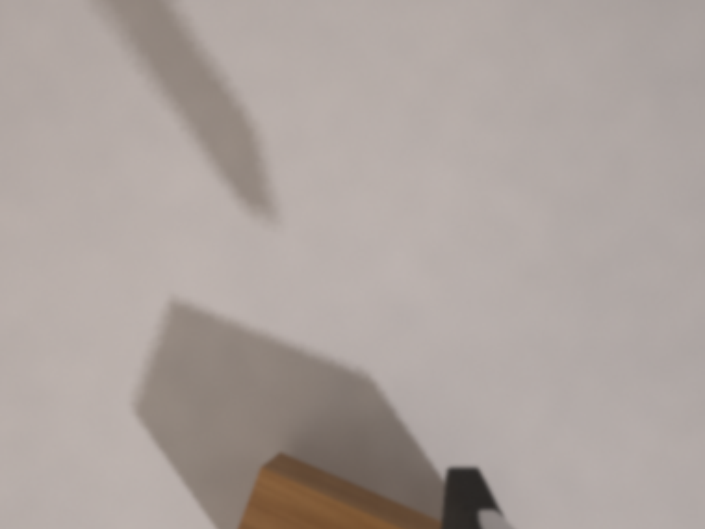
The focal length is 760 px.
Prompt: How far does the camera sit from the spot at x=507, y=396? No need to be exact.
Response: 18 cm

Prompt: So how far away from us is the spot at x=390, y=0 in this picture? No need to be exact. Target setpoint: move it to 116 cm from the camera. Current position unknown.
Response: 19 cm

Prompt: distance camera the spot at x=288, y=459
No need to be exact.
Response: 18 cm

